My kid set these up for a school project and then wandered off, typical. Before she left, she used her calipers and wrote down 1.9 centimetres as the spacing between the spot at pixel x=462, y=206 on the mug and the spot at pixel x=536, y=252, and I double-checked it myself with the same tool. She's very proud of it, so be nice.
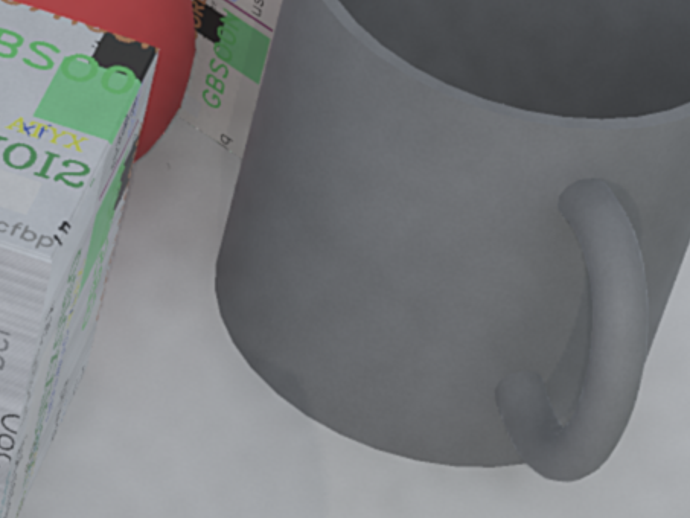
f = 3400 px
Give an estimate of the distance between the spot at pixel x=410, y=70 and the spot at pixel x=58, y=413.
Straight line: 10.3 centimetres.
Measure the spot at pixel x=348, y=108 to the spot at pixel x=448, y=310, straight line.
Straight line: 4.8 centimetres.
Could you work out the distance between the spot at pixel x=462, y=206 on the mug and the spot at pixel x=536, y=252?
1.9 centimetres
